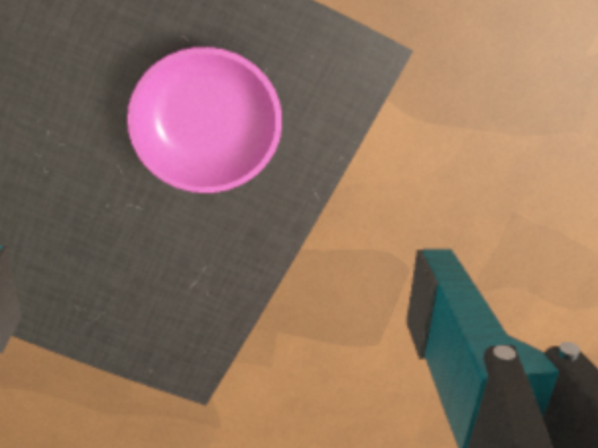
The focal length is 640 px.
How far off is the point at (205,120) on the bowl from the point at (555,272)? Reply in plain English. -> From the point at (205,120) on the bowl to the point at (555,272) it is 0.245 metres.
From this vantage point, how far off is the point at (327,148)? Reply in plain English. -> Measured from the camera, the point at (327,148) is 0.343 metres away.
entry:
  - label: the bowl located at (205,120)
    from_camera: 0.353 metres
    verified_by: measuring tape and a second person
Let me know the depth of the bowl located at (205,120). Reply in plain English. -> The range from the camera to the bowl located at (205,120) is 0.353 metres.
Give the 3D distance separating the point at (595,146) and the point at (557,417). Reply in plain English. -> Straight-line distance, the point at (595,146) to the point at (557,417): 0.304 metres.
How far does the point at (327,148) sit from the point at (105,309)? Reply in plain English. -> As the crow flies, the point at (105,309) to the point at (327,148) is 0.183 metres.
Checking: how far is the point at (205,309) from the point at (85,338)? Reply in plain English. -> The 3D distance between the point at (205,309) and the point at (85,338) comes to 0.089 metres.
